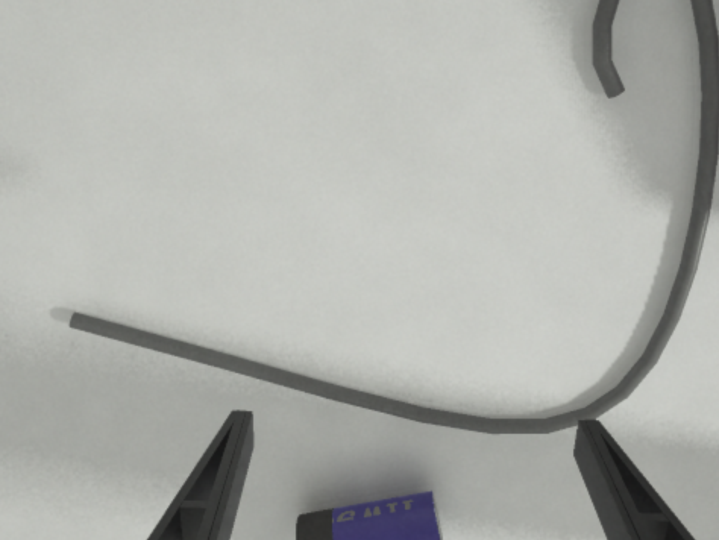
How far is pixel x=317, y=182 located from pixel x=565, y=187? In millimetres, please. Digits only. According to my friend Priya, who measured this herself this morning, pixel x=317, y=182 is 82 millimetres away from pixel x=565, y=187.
82

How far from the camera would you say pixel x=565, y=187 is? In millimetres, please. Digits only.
247

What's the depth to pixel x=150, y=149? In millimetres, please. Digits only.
242

